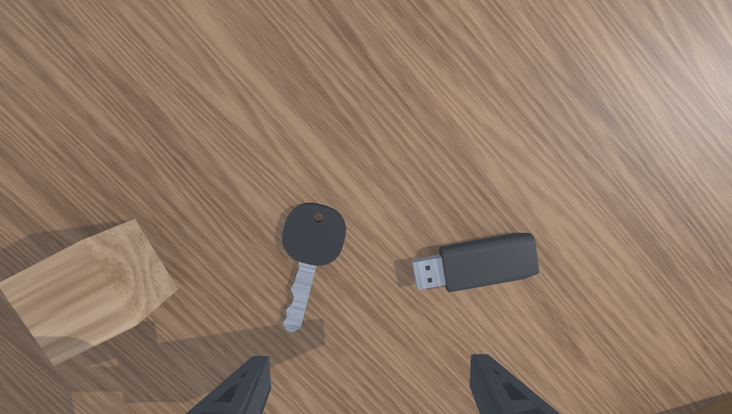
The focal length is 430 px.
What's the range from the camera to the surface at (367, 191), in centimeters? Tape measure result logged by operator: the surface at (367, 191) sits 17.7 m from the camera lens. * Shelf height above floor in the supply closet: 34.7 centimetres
It looks closer to 17.7 centimetres, so I'd double-check that 17.7 m.
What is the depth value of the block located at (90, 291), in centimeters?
The depth is 14.8 centimetres.
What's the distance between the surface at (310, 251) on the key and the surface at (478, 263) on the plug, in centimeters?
I'd say 6.8 centimetres.
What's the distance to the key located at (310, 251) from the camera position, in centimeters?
Estimated at 17.8 centimetres.
